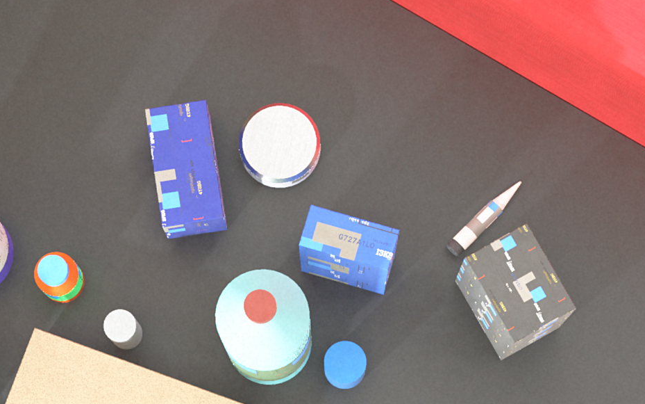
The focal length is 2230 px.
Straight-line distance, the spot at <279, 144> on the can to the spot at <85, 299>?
0.26 metres
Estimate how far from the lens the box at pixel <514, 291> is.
2.16 metres
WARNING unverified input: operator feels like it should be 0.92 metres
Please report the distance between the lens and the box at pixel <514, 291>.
2.16 metres
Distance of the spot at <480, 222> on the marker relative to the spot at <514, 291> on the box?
0.18 metres
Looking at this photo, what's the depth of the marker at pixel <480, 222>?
2.32 metres
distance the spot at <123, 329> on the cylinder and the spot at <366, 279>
0.25 metres
